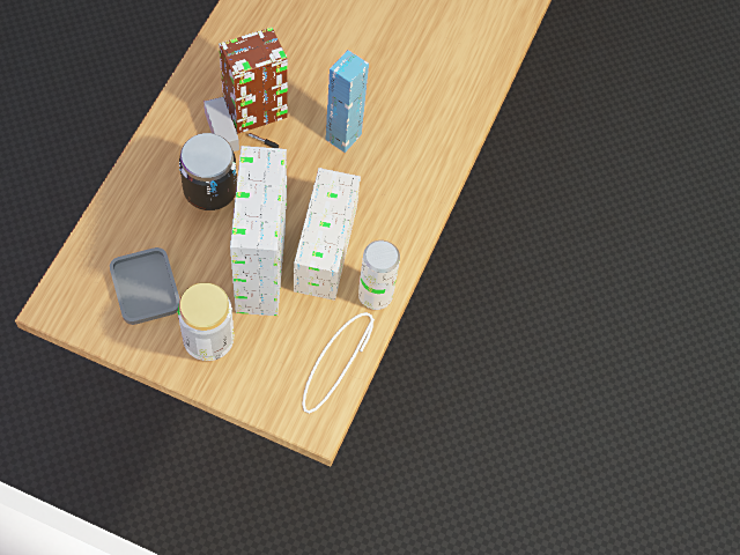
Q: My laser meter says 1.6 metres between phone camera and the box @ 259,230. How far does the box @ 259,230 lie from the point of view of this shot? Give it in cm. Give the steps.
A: Depth ~ 160.0 cm (as stated)
So the depth is 160.0 cm.
